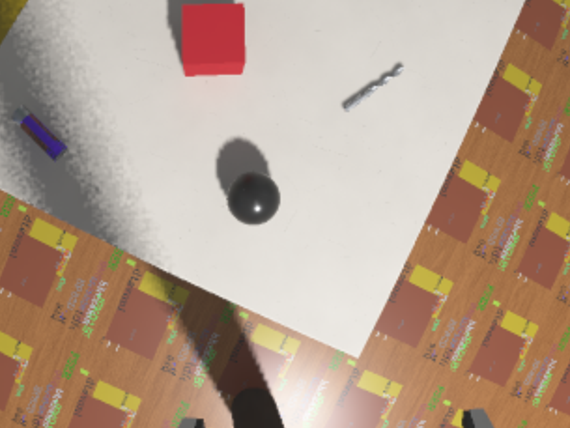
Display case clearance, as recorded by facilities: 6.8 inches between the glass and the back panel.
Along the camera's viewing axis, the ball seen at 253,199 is 16.8 inches out.
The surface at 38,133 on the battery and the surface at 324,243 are 9.4 inches apart.
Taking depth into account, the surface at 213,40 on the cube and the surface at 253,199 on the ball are 4.6 inches apart.
